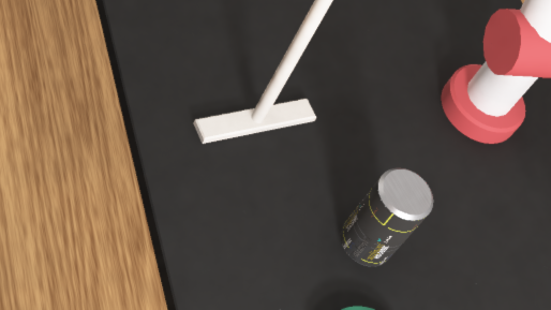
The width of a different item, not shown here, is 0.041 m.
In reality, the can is 0.06 m wide.
